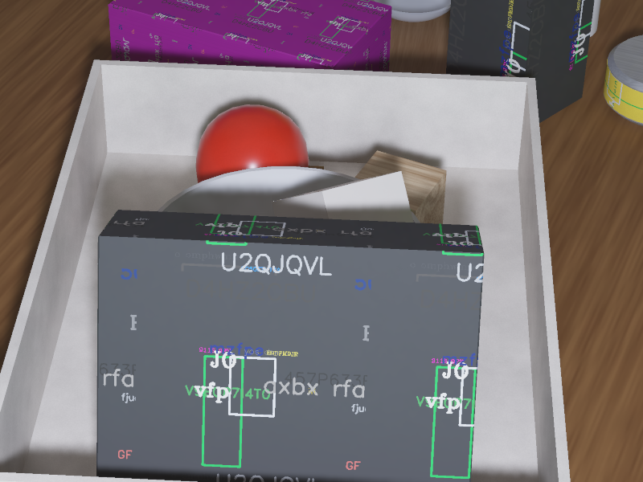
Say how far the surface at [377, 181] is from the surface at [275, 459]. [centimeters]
19.5
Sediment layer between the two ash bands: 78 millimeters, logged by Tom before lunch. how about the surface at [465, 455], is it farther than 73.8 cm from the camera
Yes
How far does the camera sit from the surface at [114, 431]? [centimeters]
90
